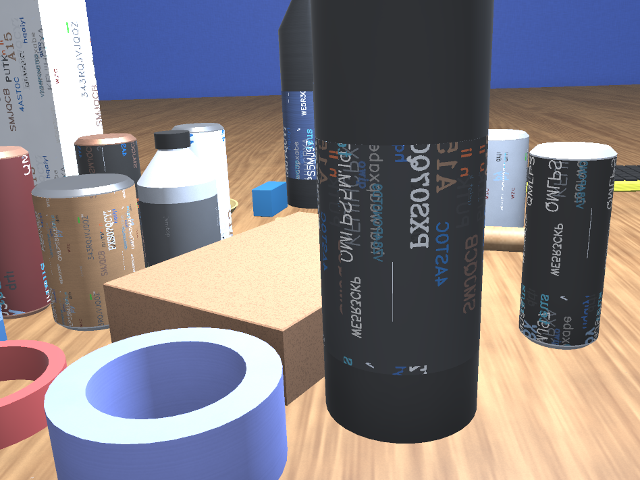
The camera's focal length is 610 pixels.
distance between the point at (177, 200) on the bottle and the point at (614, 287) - 37.7 cm
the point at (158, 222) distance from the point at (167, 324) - 14.4 cm
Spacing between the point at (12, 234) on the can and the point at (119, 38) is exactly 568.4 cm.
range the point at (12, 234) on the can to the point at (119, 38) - 568.4 cm
